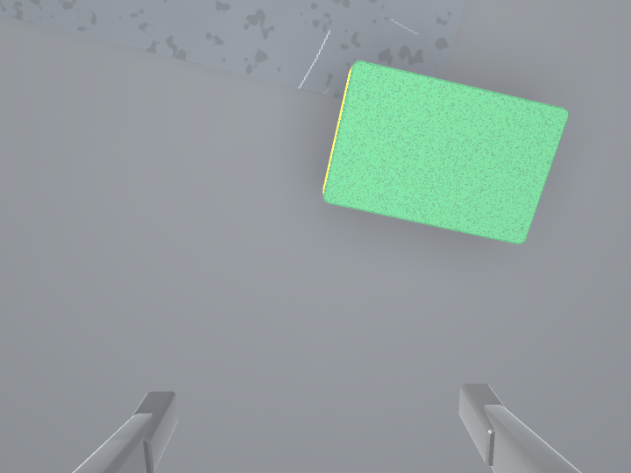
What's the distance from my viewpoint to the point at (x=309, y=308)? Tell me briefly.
The depth is 28 cm.
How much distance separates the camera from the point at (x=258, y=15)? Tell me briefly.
23.8 cm, roughly.
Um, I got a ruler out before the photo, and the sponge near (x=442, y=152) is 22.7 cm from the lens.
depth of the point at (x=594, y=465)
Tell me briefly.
Depth: 30.8 cm.
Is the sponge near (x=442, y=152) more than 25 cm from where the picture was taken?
No
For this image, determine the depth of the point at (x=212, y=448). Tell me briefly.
The camera is 30.7 cm from the point at (x=212, y=448).
